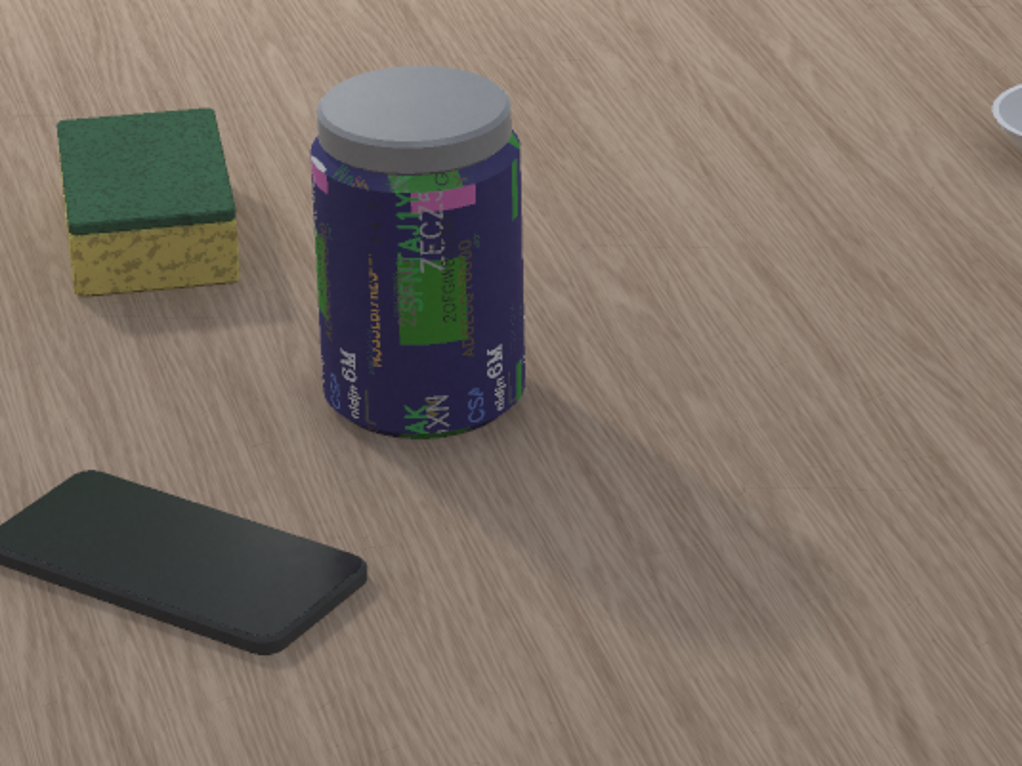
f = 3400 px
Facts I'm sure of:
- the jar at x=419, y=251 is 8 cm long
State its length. 8 cm.
